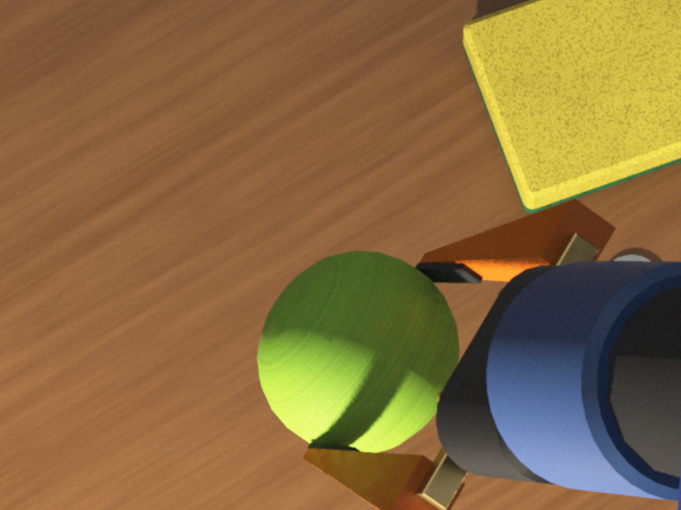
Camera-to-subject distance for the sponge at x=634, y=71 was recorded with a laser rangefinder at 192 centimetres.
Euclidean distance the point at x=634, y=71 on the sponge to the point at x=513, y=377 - 59 centimetres
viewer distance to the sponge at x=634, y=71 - 192 centimetres
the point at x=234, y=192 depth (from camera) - 194 centimetres
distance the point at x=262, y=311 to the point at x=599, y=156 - 16 centimetres
